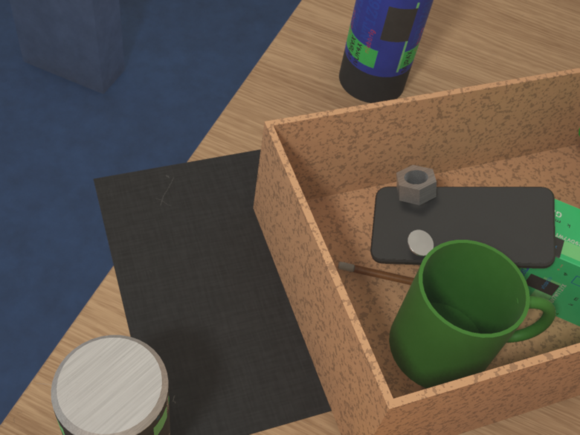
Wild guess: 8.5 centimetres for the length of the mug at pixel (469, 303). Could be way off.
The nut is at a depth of 63.2 centimetres.
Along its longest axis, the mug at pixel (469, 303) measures 12.9 centimetres.
